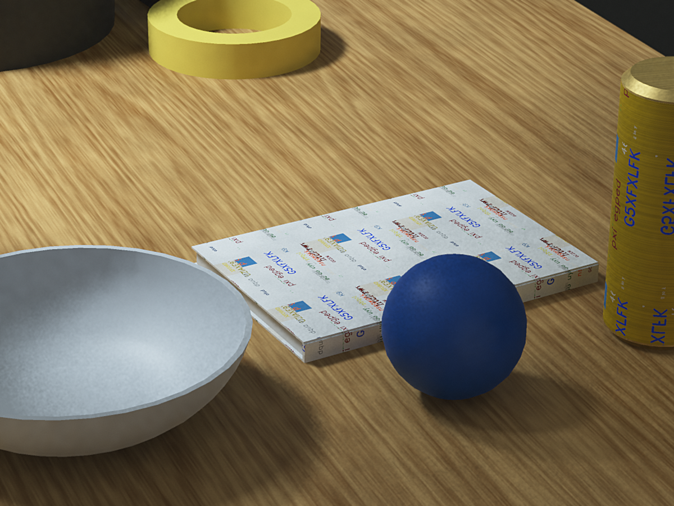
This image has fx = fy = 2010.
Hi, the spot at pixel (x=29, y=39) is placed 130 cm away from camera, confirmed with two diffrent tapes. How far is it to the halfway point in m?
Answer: That comes to 0.65 metres.
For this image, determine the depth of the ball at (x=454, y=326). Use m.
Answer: Depth: 0.892 metres.
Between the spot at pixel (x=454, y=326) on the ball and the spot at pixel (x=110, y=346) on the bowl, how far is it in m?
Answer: It comes to 0.174 metres.
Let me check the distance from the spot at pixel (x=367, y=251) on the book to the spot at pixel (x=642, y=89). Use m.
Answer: 0.189 metres
